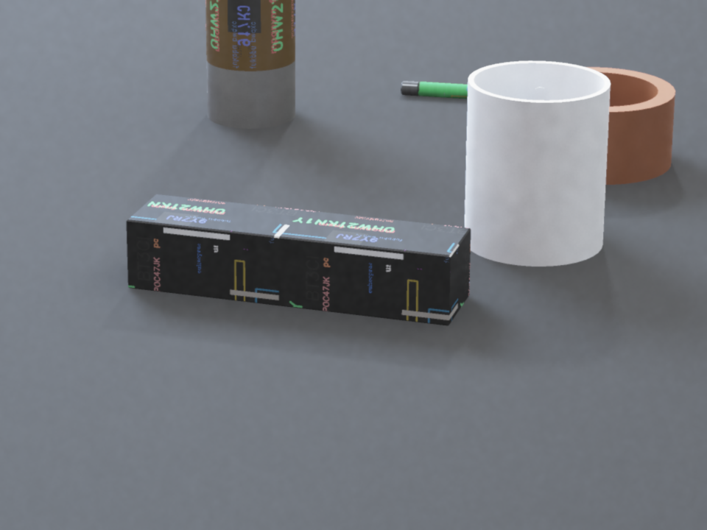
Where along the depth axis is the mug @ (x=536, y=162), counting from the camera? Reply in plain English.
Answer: About 53.9 inches.
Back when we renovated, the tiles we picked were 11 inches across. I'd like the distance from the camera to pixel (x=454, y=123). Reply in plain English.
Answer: Roughly 64.6 inches from the viewpoint.
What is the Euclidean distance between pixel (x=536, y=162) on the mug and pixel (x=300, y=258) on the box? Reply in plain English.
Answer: Looks like 6 inches.
